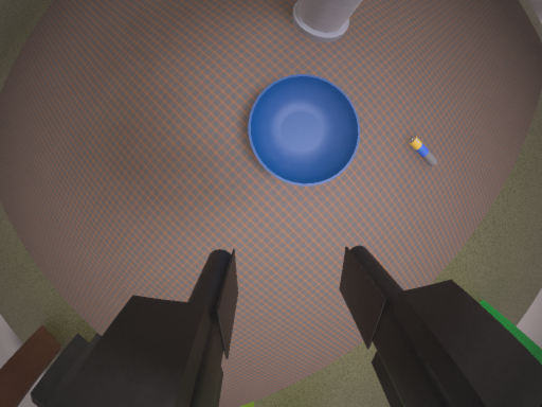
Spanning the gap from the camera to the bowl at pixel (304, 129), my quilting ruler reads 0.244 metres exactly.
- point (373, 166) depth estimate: 0.259 metres
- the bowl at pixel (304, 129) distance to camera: 0.244 metres
